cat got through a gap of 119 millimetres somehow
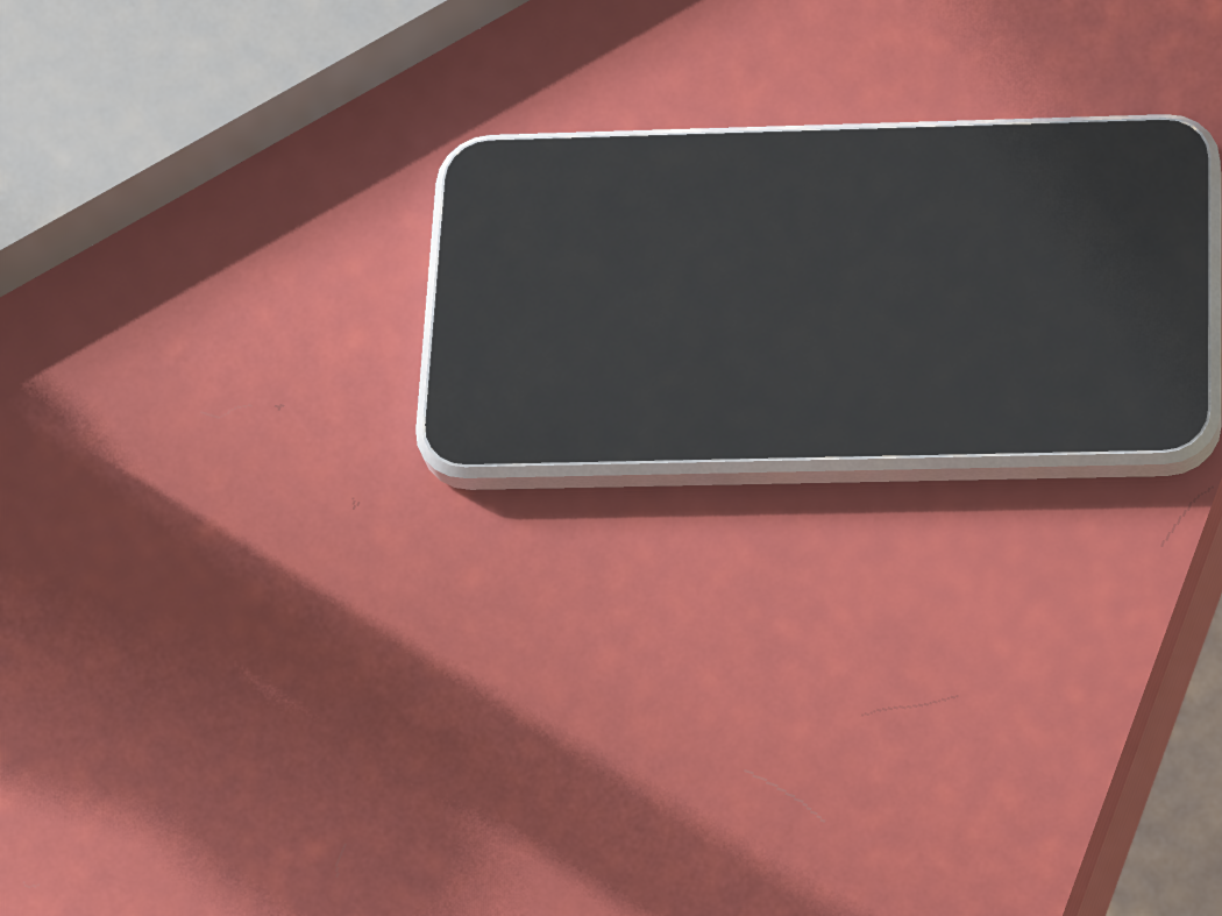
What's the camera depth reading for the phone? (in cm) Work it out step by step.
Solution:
Real size: about 14.2 cm
Edges: (426, 309), (1221, 294)
Apparent size = sqrt((1221 - 426)^2 + (309 - 294)^2) = 795 px
Focal length: about 4430 px
Distance from the camera = focal length * real size / apparent size = 4430 * 14.2 / 795 = 79.1 cm
